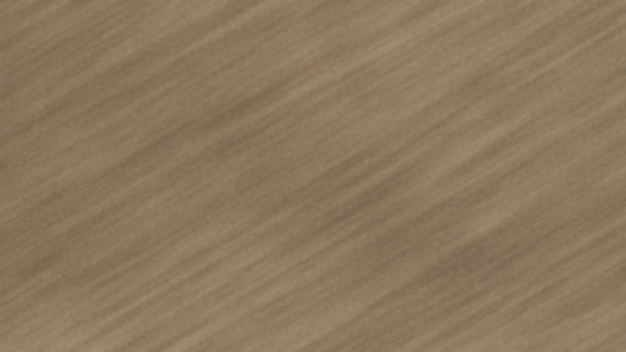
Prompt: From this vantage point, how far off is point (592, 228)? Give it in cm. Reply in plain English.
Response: Approximately 17.1 cm.

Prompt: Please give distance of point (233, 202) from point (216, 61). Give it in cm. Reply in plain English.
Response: That's roughly 3 cm.

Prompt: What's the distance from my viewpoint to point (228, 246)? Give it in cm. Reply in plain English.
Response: The camera is 17.9 cm from point (228, 246).

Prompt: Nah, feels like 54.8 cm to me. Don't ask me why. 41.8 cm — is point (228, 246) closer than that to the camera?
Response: yes

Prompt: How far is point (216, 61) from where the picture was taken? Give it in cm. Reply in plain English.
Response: 17.5 cm, roughly.

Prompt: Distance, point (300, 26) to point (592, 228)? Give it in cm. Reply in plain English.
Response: It's about 7.5 cm.

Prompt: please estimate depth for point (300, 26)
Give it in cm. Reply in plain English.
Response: Its depth is about 17.2 cm.

